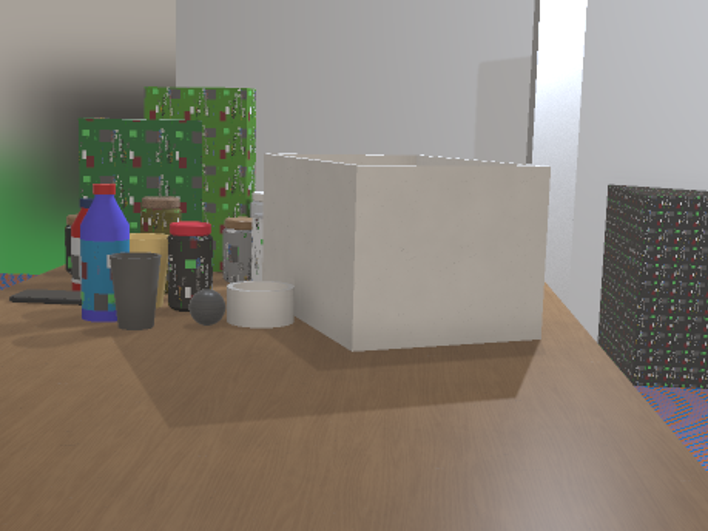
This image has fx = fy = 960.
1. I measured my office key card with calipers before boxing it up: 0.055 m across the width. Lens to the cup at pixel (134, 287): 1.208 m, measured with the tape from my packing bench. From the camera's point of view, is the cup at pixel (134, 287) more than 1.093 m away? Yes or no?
yes
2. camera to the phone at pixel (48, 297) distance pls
1.388 m
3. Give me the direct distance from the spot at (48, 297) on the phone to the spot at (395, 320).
0.548 m
